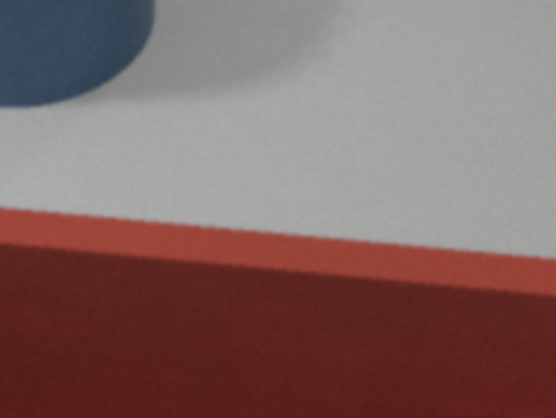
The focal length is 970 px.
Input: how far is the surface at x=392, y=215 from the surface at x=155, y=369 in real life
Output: Roughly 112 mm.
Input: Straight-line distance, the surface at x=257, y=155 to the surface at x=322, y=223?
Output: roughly 31 mm
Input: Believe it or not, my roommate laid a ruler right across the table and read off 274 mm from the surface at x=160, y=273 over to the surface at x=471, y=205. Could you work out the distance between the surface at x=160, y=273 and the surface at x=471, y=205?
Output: The answer is 274 mm.
